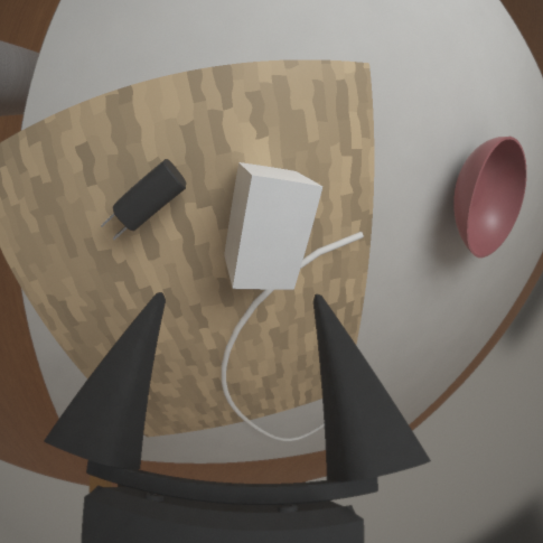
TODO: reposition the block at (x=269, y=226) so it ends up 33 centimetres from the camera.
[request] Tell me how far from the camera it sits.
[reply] About 15.6 centimetres.
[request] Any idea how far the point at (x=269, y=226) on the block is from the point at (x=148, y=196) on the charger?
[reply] About 7.6 centimetres.
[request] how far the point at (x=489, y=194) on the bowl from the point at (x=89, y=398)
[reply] About 41.4 centimetres.
